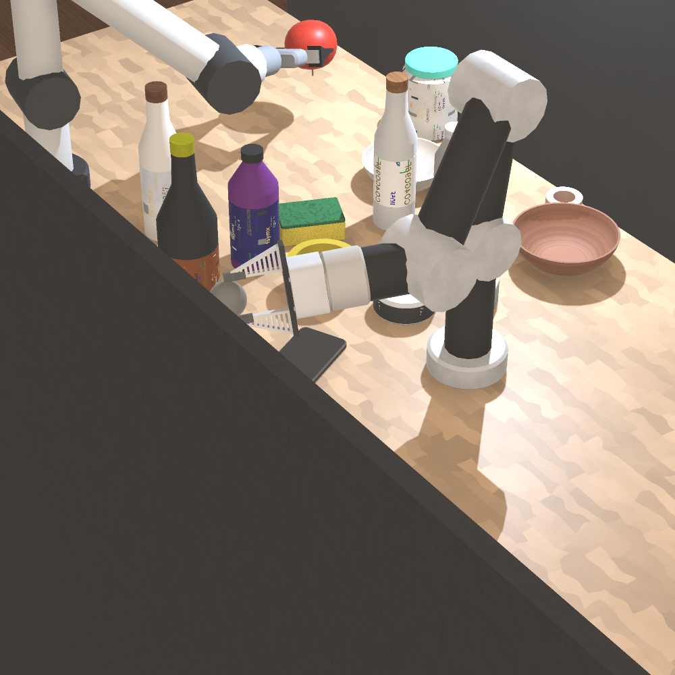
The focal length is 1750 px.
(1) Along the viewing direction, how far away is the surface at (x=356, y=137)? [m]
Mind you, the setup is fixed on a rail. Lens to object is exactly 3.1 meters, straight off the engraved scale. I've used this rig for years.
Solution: 3.1 meters
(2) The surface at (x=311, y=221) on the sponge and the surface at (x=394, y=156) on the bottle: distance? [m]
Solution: 0.17 meters
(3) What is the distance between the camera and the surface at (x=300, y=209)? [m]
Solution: 2.84 meters
